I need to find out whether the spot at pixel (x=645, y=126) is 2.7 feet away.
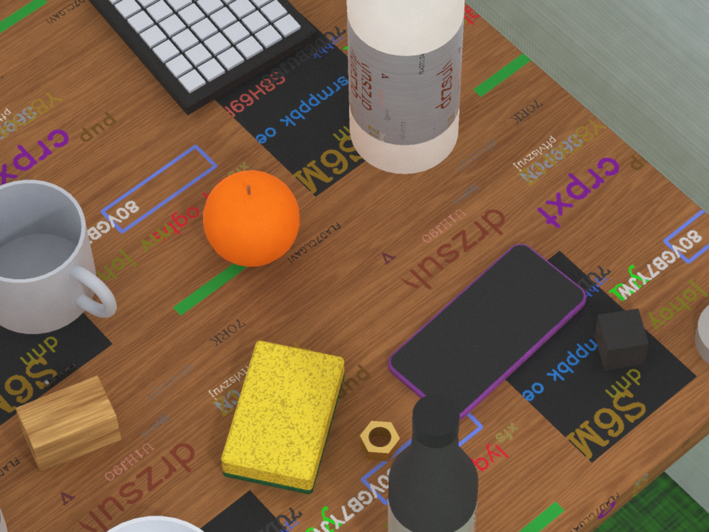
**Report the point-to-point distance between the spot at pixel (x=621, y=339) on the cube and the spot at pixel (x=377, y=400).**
About 0.6 feet

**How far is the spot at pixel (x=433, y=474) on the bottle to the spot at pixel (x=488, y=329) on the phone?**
About 0.9 feet

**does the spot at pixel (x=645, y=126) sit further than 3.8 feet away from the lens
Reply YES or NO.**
YES

